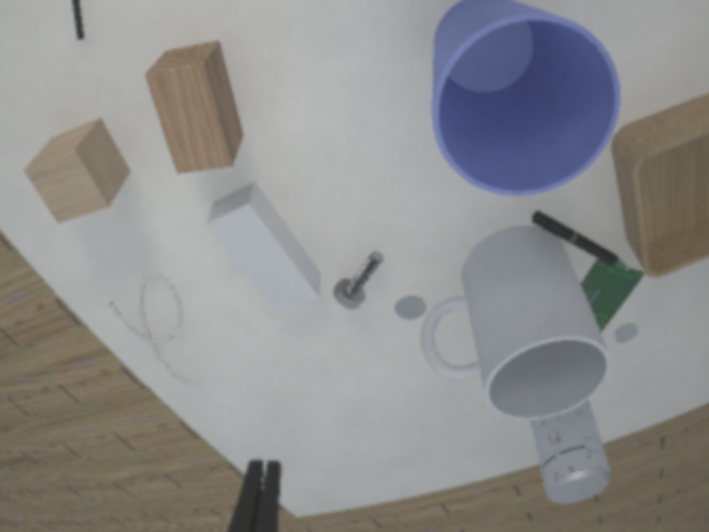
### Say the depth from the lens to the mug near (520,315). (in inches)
Approximately 13.3 inches

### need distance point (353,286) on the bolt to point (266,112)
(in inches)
Approximately 5.6 inches

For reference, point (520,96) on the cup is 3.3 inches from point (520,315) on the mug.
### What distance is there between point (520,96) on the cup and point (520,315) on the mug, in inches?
3.3 inches

